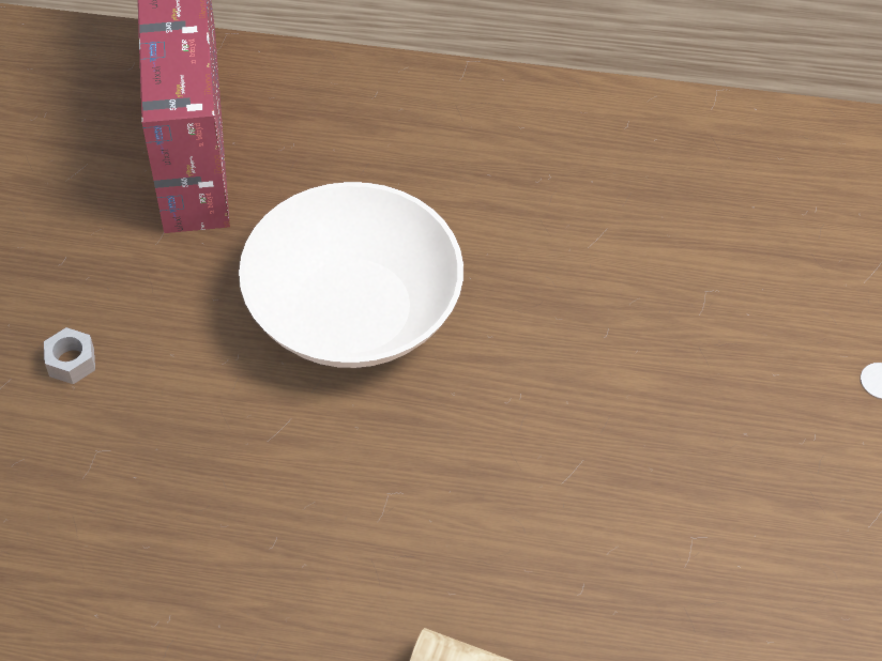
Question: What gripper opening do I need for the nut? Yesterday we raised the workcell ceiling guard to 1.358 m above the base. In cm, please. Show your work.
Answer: Distance ≈ 82.2 cm
Edge pixels: (45, 357), (93, 353)
Span in the image = √((93 - 45)² + (357 - 353)²) = 48 px
Focal length ≈ 1490 px
Physical span = distance × span in the image / focal length = 82.2 × 48 / 1490 = 2.6 cm
